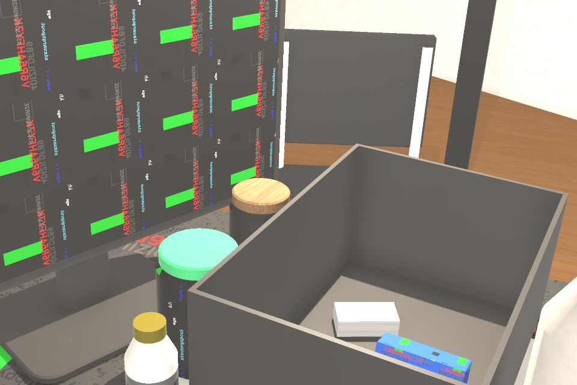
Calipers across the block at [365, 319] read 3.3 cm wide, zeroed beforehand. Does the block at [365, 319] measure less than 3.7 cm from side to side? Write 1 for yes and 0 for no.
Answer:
1
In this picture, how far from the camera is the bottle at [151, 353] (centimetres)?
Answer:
54
